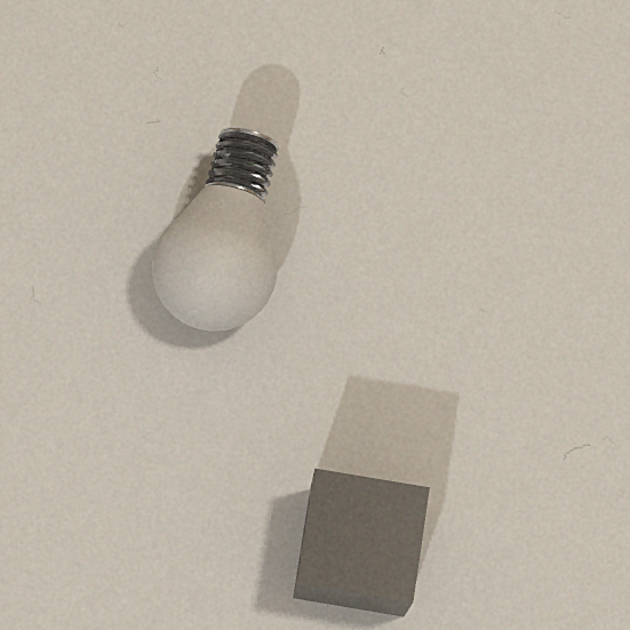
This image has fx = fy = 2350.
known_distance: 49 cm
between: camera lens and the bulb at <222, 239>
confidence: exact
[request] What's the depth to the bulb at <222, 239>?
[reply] 49 cm.
